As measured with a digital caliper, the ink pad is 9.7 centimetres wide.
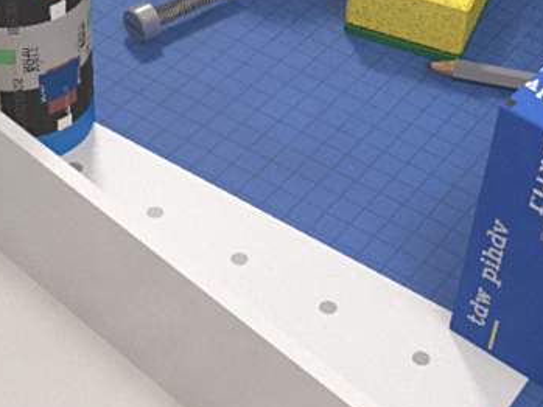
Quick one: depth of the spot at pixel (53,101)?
The spot at pixel (53,101) sits about 58.5 centimetres away.
